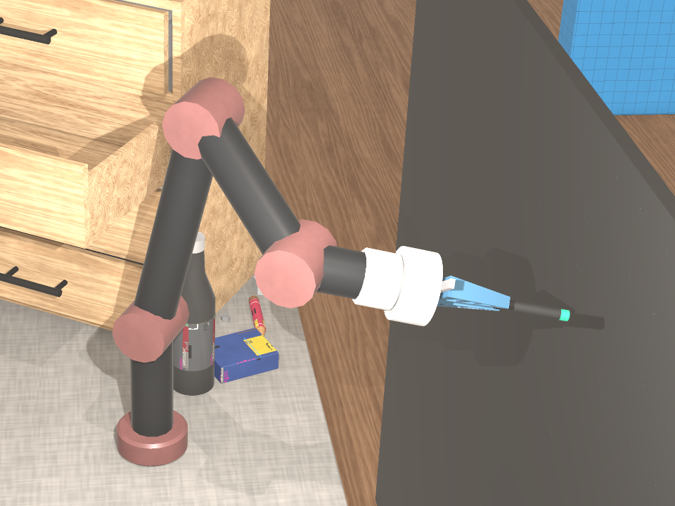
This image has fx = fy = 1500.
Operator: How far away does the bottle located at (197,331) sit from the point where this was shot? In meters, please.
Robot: Depth: 1.99 metres.
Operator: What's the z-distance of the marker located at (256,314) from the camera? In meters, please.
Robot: It's about 2.2 metres away.
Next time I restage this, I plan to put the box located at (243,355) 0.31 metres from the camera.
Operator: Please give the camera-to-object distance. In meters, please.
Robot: Maybe 2.08 metres.
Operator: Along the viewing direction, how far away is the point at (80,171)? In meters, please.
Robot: Looks like 1.78 metres.
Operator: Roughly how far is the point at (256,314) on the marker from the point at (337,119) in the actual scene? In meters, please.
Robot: Close to 2.89 metres.
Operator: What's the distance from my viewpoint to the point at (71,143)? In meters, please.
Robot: About 2.08 metres from the camera.
